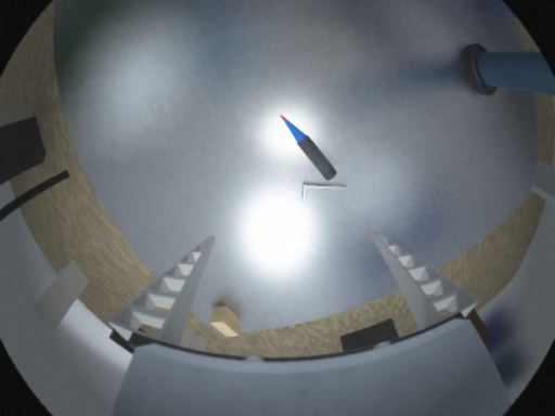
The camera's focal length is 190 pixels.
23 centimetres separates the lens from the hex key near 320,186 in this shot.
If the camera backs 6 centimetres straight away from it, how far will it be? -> 29 centimetres
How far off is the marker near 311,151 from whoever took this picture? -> 20 centimetres
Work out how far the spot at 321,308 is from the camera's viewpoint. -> 35 centimetres
